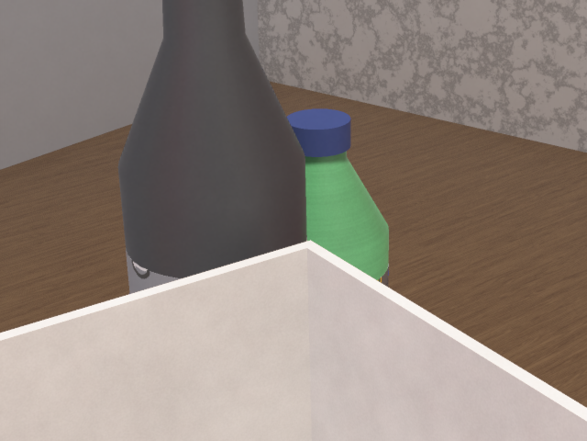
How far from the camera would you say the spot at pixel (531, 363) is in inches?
91.5 inches.

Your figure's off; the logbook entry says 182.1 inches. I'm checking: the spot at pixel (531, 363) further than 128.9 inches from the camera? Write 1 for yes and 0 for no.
1

